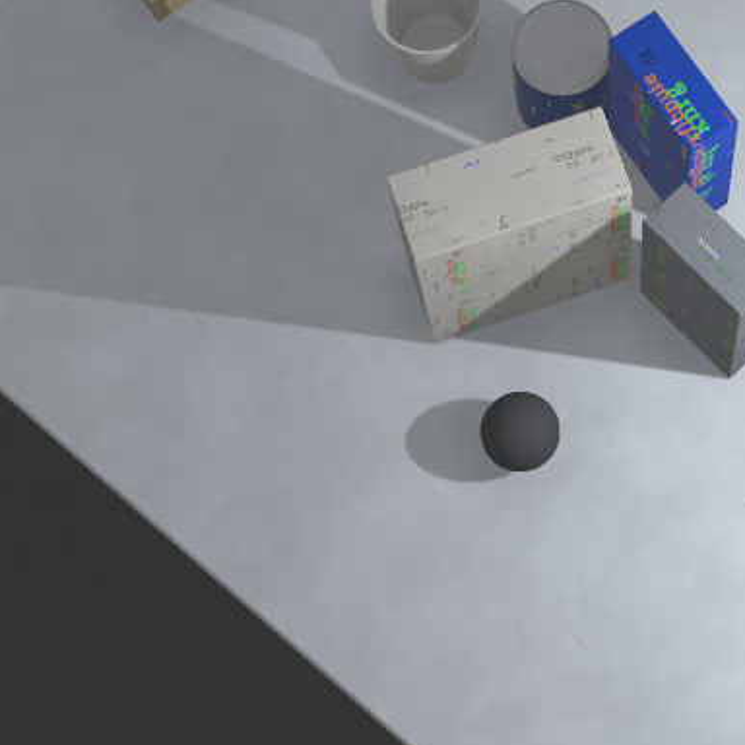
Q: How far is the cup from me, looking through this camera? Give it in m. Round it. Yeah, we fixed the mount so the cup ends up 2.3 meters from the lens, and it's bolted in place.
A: Relative to the camera, the cup sits at a depth of 2.3 meters.
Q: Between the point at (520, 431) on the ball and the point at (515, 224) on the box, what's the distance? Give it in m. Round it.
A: Measured point to point, the point at (520, 431) on the ball and the point at (515, 224) on the box are 0.2 meters apart.
